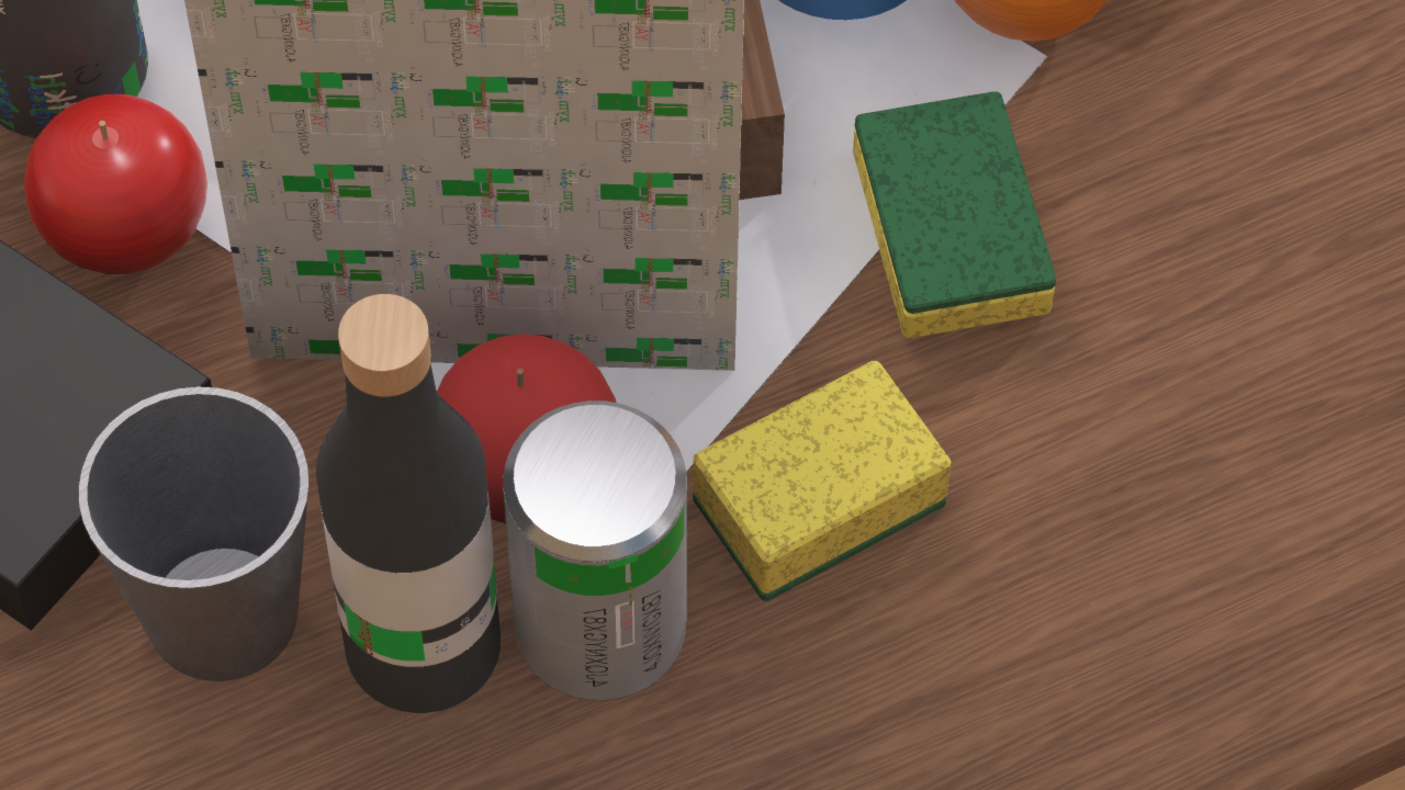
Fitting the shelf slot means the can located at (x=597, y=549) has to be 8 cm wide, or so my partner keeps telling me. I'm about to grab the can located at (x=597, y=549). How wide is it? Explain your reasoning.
Distance from the camera ~ 141.0 cm
Edges: (508, 550), (686, 550)
Size in pixels = 686 - 508 = 178 px
Focal length ~ 3890 px
Physical size = distance from the camera * size in pixels / focal length = 141.0 * 178 / 3890 = 6.5 cm
